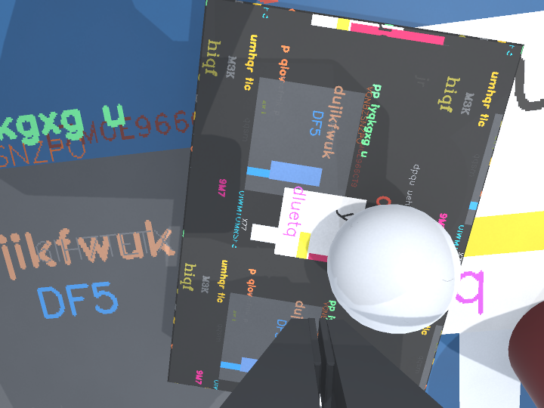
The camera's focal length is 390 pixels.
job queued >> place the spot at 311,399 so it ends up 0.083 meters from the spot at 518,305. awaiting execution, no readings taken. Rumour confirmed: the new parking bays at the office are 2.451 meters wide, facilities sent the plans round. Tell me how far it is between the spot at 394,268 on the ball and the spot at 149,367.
About 0.14 meters.

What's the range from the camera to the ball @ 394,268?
I'd say 0.103 meters.

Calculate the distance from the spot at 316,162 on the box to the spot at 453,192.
0.049 meters or so.

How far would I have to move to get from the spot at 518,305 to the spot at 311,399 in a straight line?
About 0.147 meters, straight-line.

